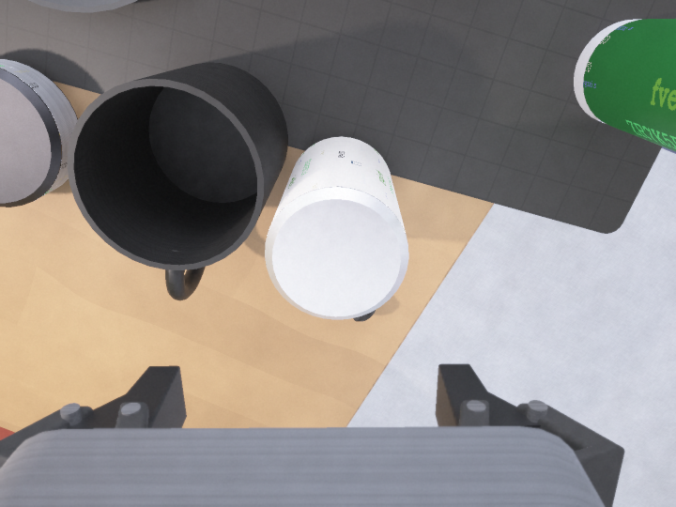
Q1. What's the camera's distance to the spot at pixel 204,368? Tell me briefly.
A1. The spot at pixel 204,368 sits 0.417 m from the camera.

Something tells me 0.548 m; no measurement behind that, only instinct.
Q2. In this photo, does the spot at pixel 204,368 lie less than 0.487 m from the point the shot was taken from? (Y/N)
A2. Y

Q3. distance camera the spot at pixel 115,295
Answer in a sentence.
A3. The distance from the camera to the spot at pixel 115,295 is 0.394 m.

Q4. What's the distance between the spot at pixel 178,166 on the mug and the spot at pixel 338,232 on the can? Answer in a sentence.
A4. Between the spot at pixel 178,166 on the mug and the spot at pixel 338,232 on the can, the distance is 0.158 m.

